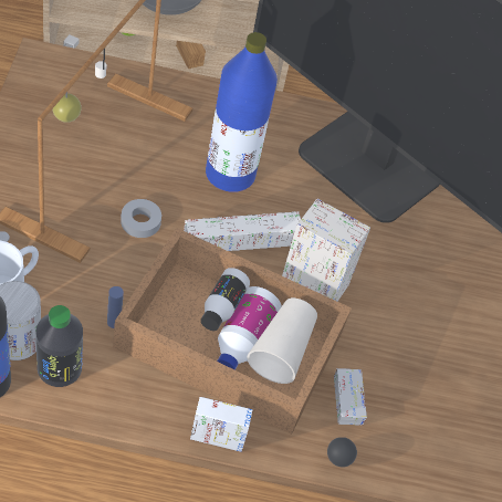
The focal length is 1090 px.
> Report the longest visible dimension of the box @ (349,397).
About 0.3 feet, I think.
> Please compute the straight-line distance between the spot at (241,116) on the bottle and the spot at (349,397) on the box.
Straight line: 1.5 feet.
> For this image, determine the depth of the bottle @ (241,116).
I'd say 5.6 feet.
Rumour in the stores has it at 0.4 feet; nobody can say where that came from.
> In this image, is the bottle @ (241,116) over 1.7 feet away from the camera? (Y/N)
Y
